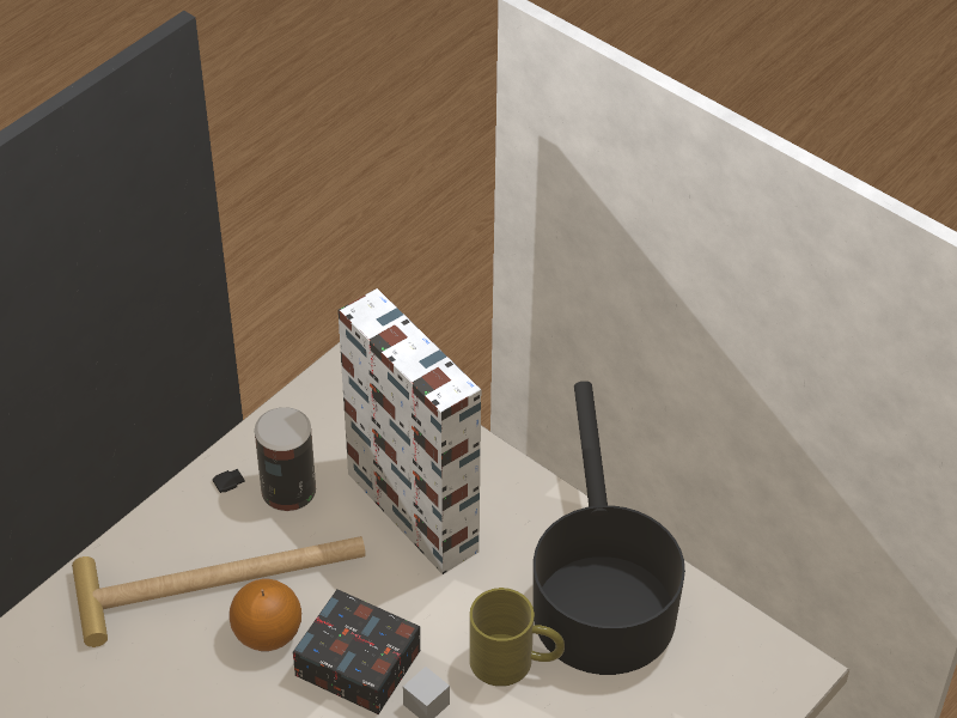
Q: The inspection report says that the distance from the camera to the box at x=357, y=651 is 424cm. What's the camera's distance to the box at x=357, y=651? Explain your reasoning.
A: Distance = 424.0 cm (as stated)
No estimate is needed, so the answer is 424.0 cm.
